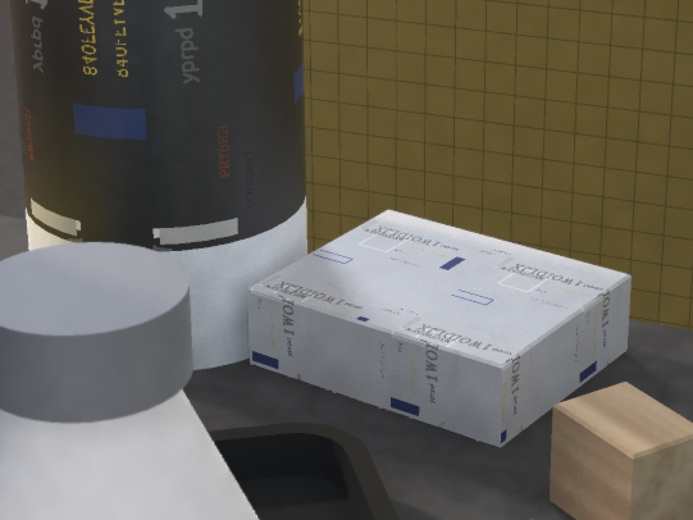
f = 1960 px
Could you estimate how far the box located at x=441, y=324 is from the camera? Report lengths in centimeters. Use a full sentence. The distance from the camera to the box located at x=441, y=324 is 56.2cm.
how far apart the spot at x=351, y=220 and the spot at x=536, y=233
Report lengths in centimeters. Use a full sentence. Measured point to point, the spot at x=351, y=220 and the spot at x=536, y=233 are 10.4cm apart.
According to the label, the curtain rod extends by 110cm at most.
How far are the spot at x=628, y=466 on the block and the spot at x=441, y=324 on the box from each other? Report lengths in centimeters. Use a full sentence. Taking depth into account, the spot at x=628, y=466 on the block and the spot at x=441, y=324 on the box are 9.1cm apart.
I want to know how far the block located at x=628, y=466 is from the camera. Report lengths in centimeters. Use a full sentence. The depth of the block located at x=628, y=466 is 48.9cm.
